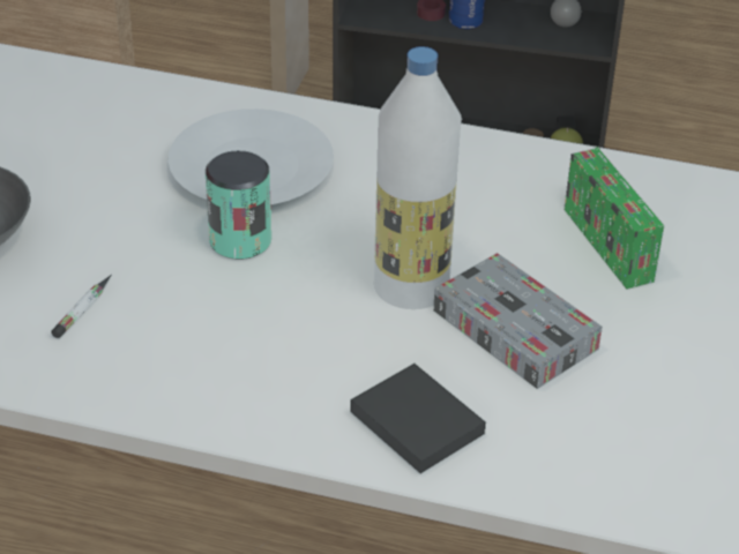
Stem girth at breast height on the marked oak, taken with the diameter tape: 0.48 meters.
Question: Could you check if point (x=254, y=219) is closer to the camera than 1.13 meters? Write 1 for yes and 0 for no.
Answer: 0

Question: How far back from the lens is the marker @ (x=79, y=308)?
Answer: 1.75 meters

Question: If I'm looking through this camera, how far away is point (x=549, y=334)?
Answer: 1.69 meters

